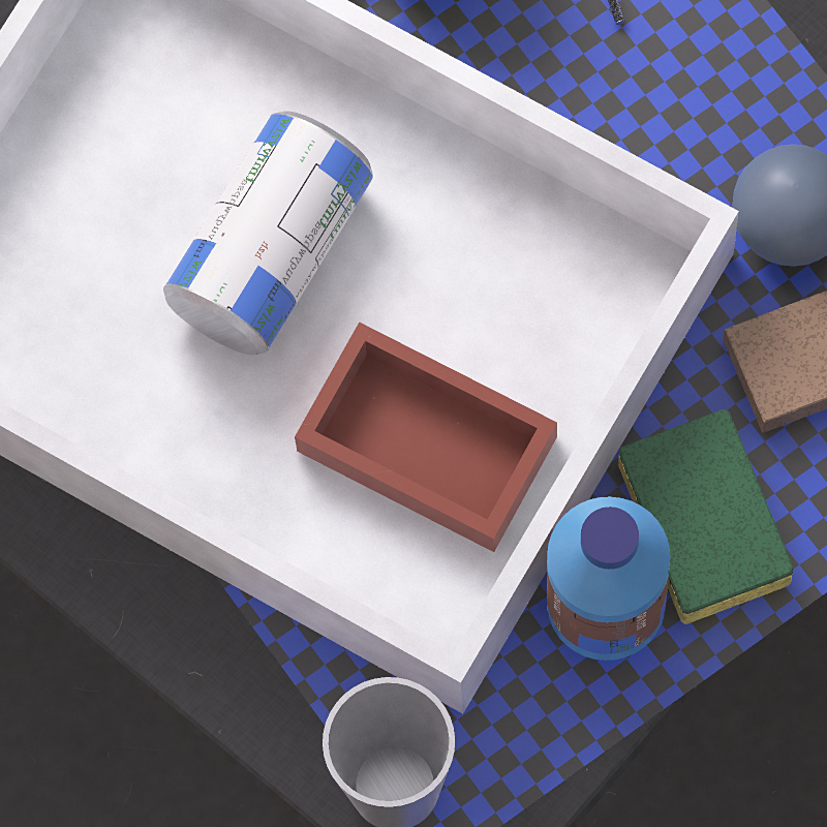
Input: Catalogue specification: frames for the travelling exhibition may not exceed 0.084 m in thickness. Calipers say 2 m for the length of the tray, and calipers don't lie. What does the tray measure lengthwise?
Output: Roughly 0.12 m. The 2 m figure must have the wrong number or unit.
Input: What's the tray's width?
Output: Roughly 0.08 m.
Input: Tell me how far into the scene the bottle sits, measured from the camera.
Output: Roughly 2.56 m.
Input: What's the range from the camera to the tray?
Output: Roughly 2.7 m.
